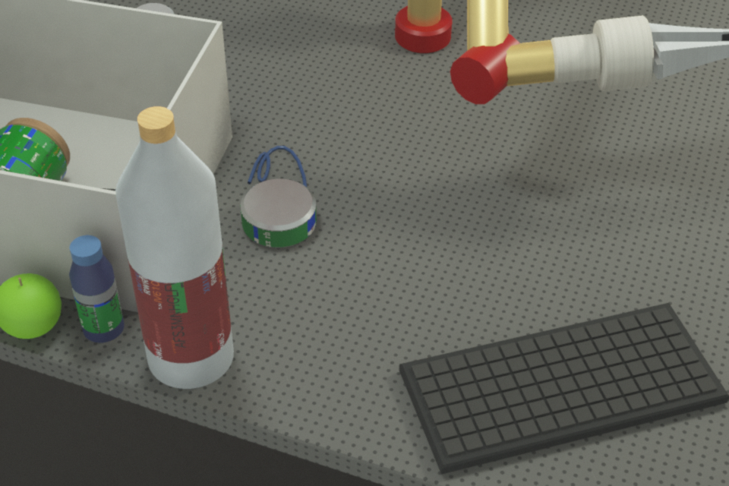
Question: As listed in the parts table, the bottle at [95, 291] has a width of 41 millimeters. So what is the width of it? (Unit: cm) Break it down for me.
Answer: True span = 4.1 cm, as given
So the width is 4.1 cm.
